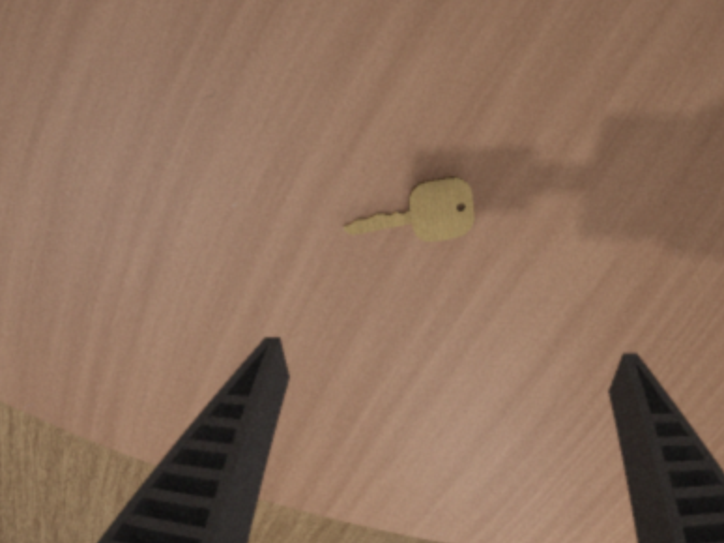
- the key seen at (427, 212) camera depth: 22.3 cm
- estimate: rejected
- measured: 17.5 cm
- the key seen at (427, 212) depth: 17.5 cm
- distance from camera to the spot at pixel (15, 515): 104.6 cm
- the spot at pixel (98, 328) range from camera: 18.7 cm
